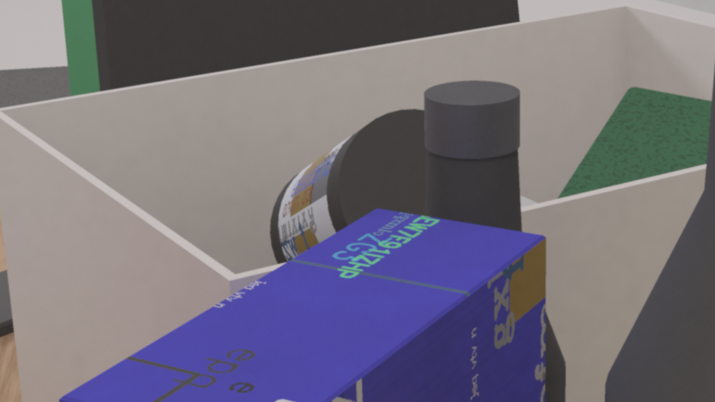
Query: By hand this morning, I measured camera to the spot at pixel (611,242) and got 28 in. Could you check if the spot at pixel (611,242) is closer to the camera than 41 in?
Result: yes
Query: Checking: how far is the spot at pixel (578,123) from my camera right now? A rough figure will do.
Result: 43 in
